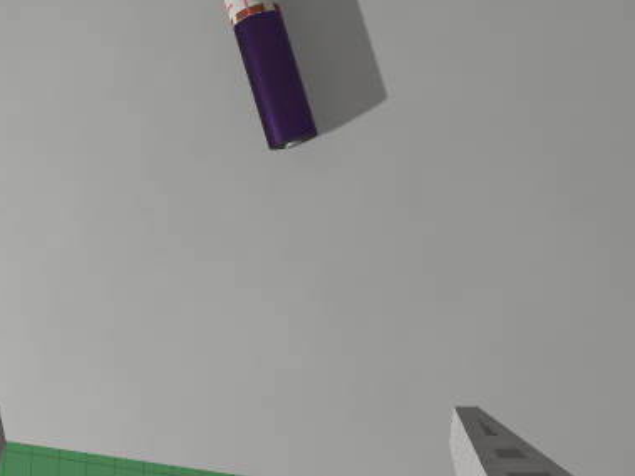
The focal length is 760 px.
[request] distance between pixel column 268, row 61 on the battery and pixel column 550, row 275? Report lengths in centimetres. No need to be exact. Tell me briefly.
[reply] I'd say 14 centimeters.
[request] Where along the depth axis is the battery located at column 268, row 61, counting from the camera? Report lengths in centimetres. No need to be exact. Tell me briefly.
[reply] Its depth is about 30 centimeters.
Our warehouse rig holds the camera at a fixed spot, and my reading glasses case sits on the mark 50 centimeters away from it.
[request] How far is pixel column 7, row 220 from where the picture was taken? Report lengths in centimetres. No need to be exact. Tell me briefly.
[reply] That's 34 centimeters.
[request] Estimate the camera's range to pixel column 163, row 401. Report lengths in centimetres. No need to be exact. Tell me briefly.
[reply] It's roughly 33 centimeters from the lens.
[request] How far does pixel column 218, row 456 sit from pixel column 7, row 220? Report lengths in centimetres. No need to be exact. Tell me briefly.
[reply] 14 centimeters or so.
